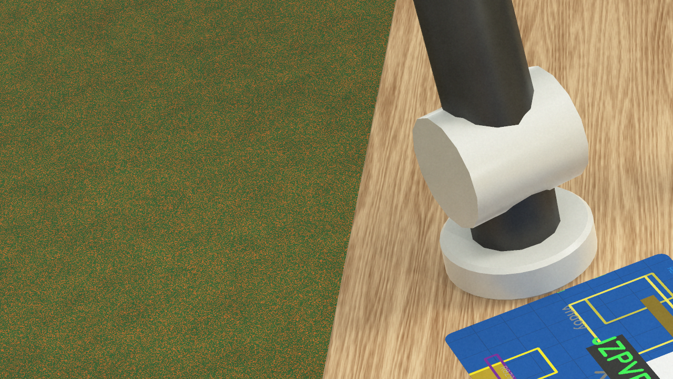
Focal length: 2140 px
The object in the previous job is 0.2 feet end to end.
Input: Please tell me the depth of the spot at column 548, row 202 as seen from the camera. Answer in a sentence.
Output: I'd estimate 6.1 feet.
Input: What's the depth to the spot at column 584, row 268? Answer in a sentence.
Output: That's 6.1 feet.
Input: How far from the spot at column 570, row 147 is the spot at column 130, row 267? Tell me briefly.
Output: 4.9 feet or so.
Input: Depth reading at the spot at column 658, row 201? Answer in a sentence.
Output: It's roughly 6.4 feet from the lens.
